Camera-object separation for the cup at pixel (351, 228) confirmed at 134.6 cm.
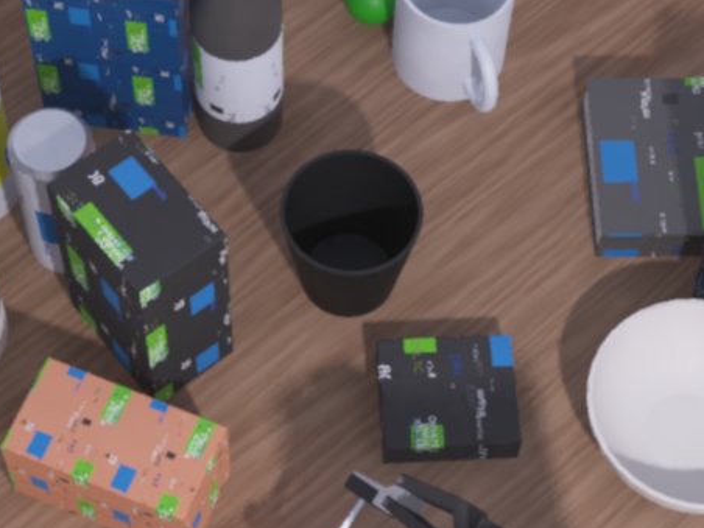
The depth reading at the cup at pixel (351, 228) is 134.6 cm.
